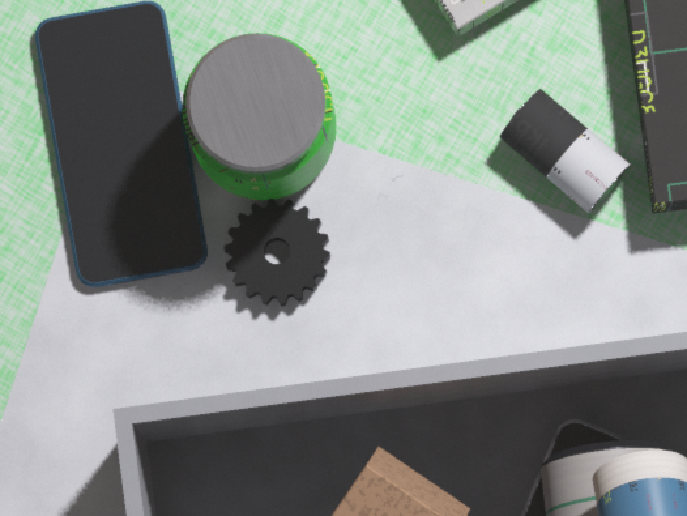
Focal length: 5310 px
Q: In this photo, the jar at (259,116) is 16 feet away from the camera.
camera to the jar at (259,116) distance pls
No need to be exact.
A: 16 feet
